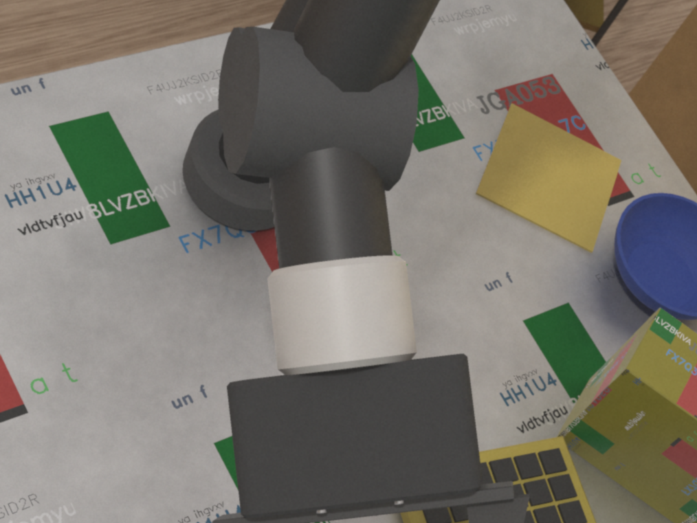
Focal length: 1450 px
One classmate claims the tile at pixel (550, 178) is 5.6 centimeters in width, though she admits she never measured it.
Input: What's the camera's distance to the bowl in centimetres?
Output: 112.7 centimeters
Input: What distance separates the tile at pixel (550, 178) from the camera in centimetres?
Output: 112.5 centimeters
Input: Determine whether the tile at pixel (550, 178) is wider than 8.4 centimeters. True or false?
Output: True
